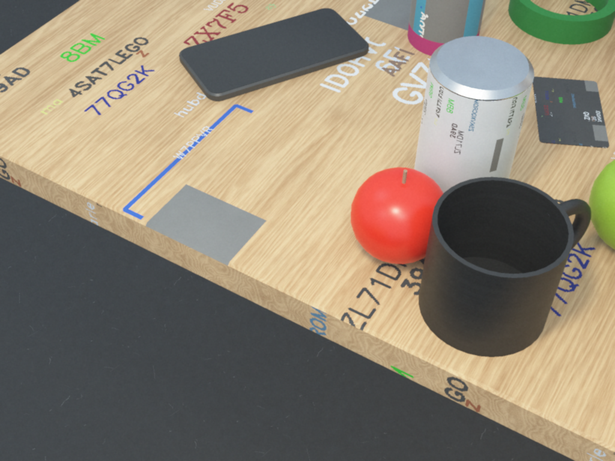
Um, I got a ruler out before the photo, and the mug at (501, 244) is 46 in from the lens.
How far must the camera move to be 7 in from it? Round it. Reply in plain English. That would be 39 in.
